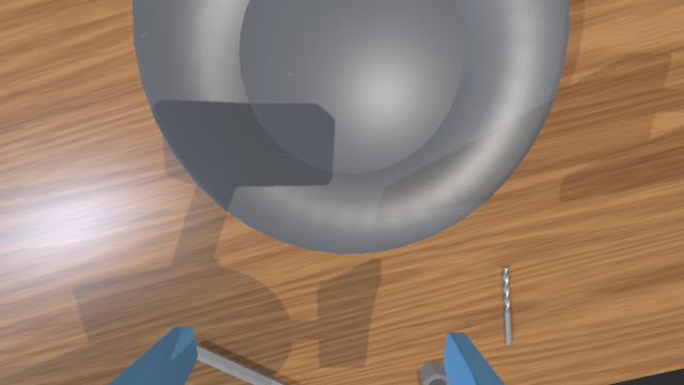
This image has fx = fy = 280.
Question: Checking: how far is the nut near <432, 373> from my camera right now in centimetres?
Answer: 19.1 centimetres

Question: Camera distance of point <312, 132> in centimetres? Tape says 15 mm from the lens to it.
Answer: About 15.3 centimetres, going by the photo. Is 15 mm a typo?

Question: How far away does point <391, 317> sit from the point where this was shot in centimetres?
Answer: 19 centimetres

